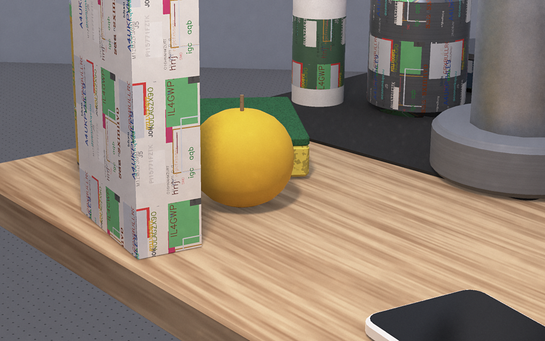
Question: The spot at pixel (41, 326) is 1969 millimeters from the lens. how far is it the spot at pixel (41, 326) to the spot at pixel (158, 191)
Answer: Going straight from the spot at pixel (41, 326) to the spot at pixel (158, 191) covers 1448 millimeters.

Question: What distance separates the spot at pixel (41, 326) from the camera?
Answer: The spot at pixel (41, 326) is at a depth of 1969 millimeters.

